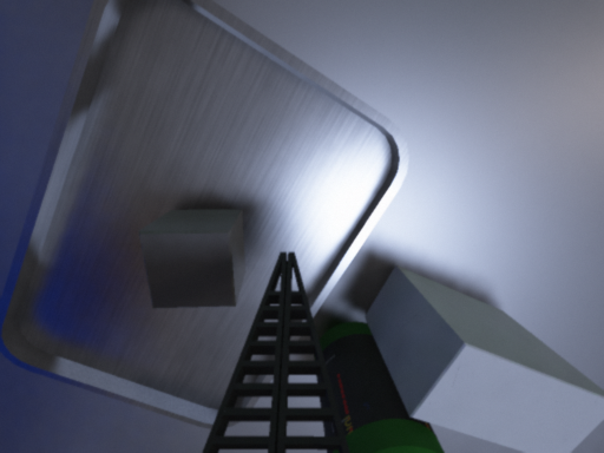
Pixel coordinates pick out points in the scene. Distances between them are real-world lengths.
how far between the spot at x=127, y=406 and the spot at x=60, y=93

24.9 cm

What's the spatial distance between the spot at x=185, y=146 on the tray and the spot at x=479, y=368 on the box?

20.8 cm

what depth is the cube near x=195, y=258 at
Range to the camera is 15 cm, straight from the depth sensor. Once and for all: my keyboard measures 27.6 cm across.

15 cm

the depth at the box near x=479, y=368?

13.8 cm

